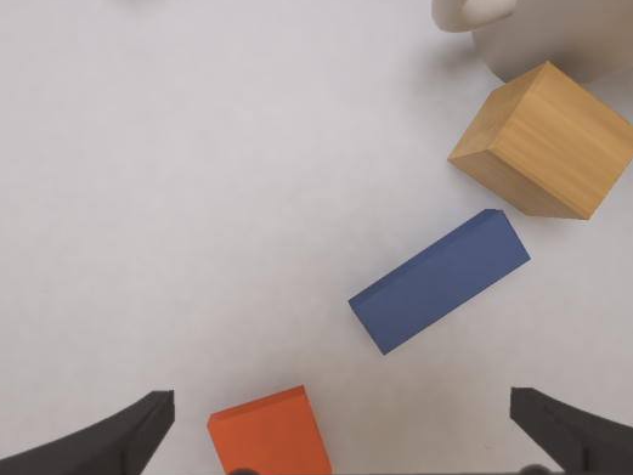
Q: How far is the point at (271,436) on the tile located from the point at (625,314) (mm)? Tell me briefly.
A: Approximately 178 mm.
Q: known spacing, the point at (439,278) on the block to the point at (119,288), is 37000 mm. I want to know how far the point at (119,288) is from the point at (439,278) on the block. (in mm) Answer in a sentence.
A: 37000 mm can't be right. It looks like about 140 mm.
